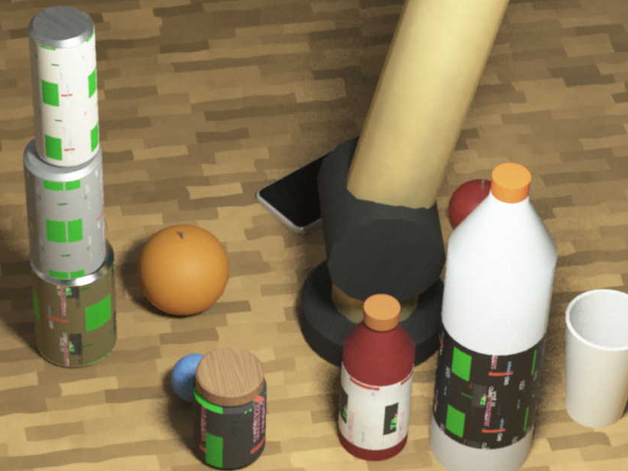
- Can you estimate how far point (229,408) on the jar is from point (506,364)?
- It's about 0.24 metres.
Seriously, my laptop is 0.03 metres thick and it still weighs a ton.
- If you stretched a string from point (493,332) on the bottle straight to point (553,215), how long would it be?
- Around 0.4 metres.
